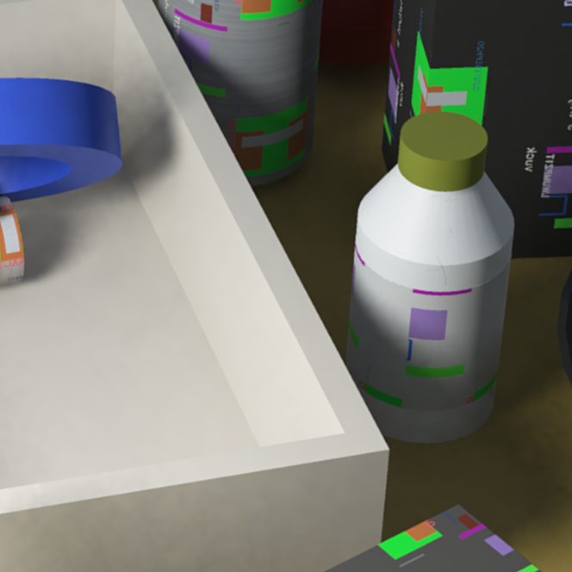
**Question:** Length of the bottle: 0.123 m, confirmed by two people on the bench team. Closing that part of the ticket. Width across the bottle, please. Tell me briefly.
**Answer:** 0.054 m wide.

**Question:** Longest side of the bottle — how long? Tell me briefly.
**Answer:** Based on your figure, 0.123 m.

